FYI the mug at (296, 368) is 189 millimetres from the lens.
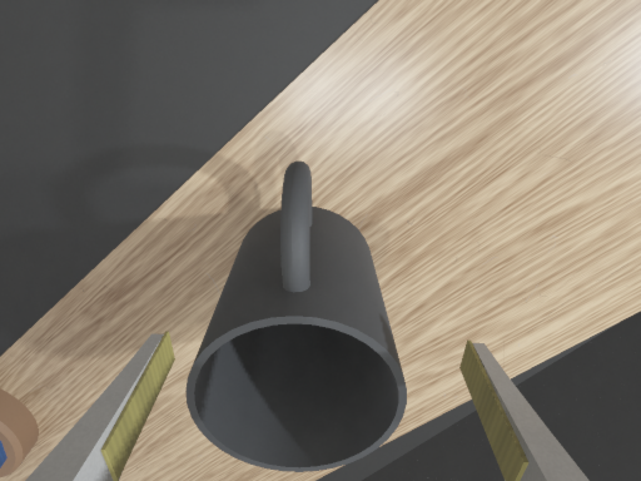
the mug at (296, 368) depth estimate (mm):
189
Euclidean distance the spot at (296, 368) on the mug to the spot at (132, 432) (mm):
100
